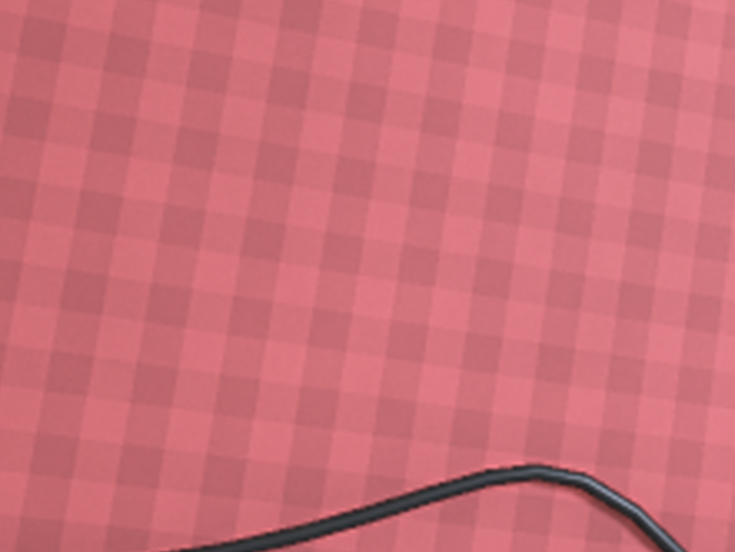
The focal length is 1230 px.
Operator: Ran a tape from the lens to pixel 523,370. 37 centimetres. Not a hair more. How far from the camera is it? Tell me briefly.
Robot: It's 37 centimetres.
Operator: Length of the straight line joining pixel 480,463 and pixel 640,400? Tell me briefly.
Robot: It comes to 5.4 centimetres.
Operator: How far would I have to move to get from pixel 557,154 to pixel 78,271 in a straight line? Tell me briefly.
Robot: It comes to 14.4 centimetres.
